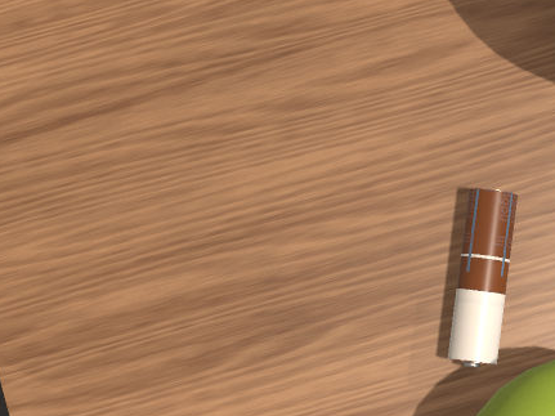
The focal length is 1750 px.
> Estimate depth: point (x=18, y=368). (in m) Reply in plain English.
Point (x=18, y=368) has a depth from the camera of 0.515m.
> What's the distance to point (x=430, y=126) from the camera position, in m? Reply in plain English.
The range from the camera to point (x=430, y=126) is 0.518m.
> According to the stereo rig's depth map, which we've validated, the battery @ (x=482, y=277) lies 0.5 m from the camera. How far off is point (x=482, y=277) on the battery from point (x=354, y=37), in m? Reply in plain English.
The segment joining point (x=482, y=277) on the battery and point (x=354, y=37) has a length of 0.082m.
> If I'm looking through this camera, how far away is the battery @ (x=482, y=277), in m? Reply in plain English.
The camera sees the battery @ (x=482, y=277) at a depth of 0.5m.
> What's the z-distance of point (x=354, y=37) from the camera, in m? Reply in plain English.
The distance between the lens and point (x=354, y=37) is 0.521m.
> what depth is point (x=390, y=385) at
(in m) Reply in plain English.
Point (x=390, y=385) sits 0.513m from the camera.
